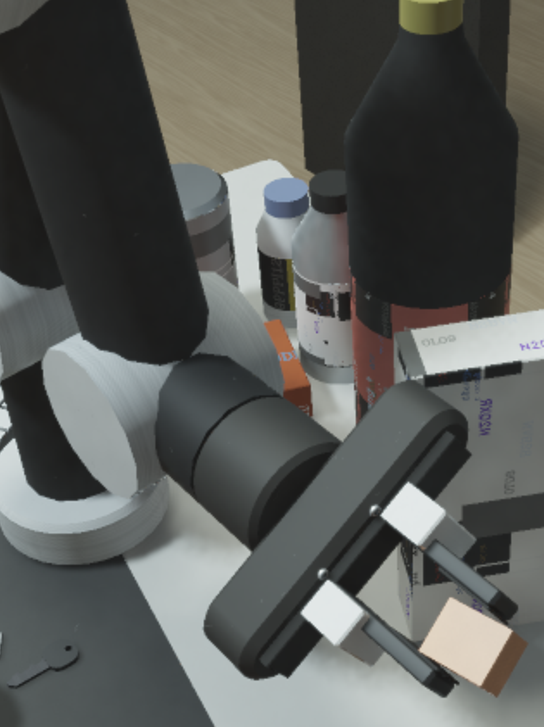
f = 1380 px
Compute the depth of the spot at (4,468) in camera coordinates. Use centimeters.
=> 83.2 cm
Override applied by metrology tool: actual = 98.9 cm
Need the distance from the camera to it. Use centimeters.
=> 98.9 cm
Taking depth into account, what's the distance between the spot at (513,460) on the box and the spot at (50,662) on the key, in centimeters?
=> 33.3 cm
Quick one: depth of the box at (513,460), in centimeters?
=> 80.1 cm
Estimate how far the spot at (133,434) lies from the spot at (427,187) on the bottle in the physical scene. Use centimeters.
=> 22.5 cm
